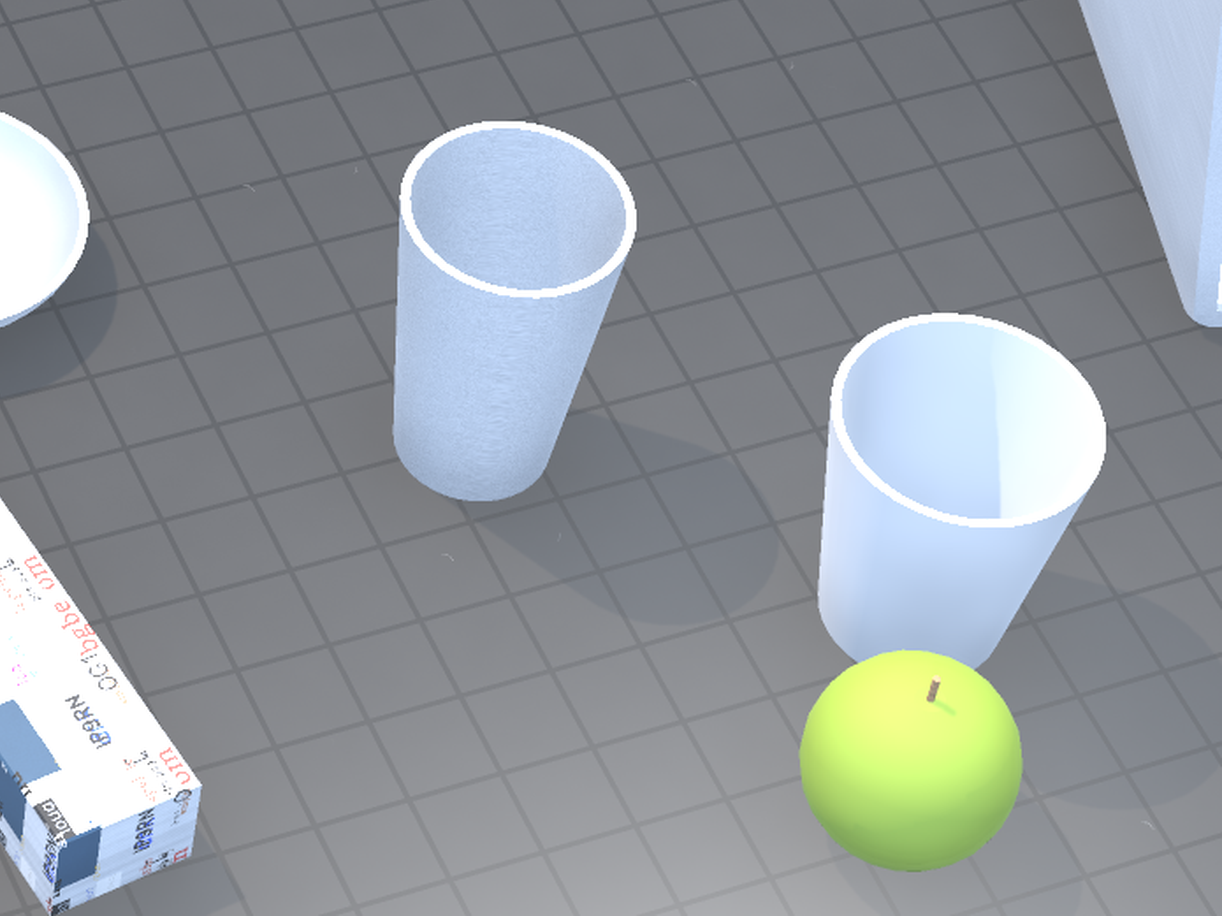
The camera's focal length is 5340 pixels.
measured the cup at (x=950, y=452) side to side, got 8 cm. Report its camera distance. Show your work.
Real size ≈ 8.0 cm (given)
Endpoints: (825, 482), (1081, 499)
Apparent size = sqrt((1081 - 825)^2 + (499 - 482)^2) = 257 px
Distance from the camera = focal length * real size / apparent size = 5340 * 8.0 / 257 = 166.2 cm
